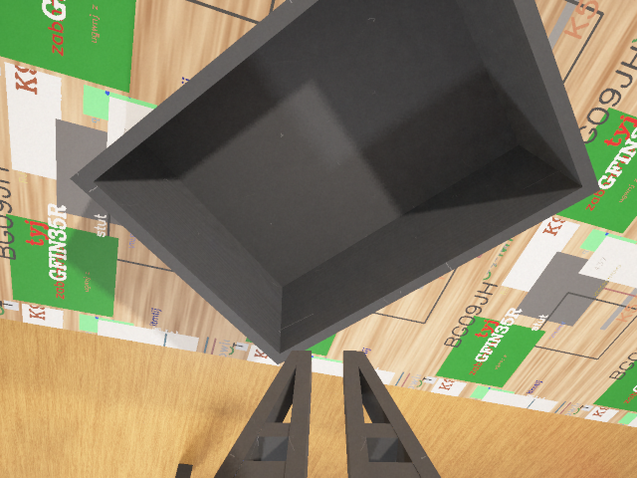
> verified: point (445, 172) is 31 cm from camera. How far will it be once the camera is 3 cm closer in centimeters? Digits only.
28
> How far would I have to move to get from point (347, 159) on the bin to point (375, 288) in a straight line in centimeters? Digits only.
9.6
